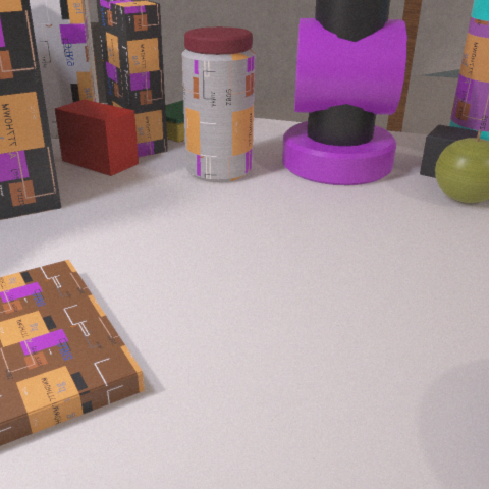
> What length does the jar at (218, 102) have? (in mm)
Approximately 152 mm
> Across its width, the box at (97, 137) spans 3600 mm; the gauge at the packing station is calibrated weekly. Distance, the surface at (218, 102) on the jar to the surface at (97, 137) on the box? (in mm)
Approximately 139 mm
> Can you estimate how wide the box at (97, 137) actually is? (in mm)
3600 mm can't be right. It looks like about 88 mm.
